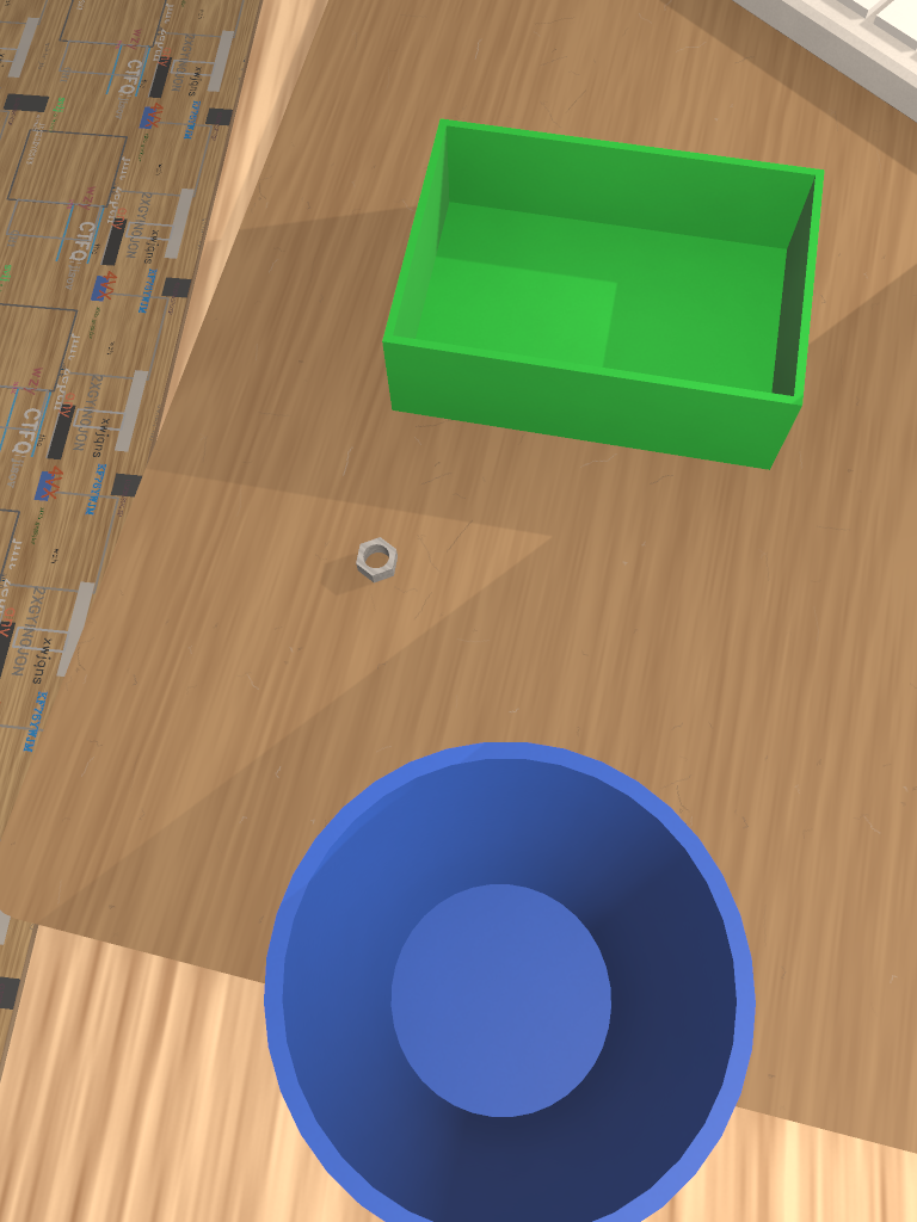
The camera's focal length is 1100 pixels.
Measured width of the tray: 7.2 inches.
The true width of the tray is 7.2 inches.
